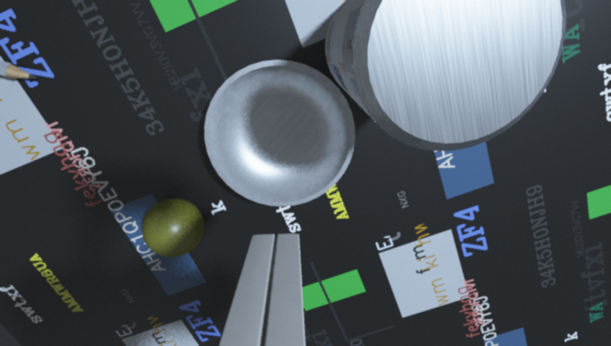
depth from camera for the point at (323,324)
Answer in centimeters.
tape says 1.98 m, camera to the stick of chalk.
29.8

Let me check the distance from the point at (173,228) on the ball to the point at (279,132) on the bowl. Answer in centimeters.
9.3

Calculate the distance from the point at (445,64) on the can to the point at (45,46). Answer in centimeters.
23.7

